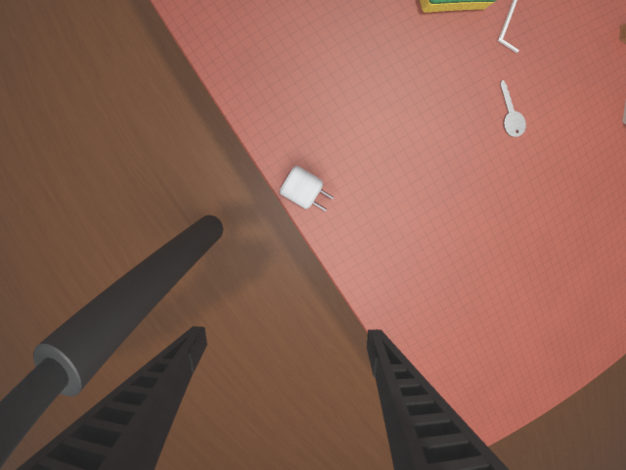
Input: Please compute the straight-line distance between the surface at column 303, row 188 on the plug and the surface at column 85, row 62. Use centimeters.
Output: roughly 119.9 centimeters
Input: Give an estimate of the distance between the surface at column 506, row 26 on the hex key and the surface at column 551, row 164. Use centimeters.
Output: approx 15 centimeters
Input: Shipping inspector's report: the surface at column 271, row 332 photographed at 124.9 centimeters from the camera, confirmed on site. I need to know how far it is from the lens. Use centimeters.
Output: The depth is 124.9 centimeters.
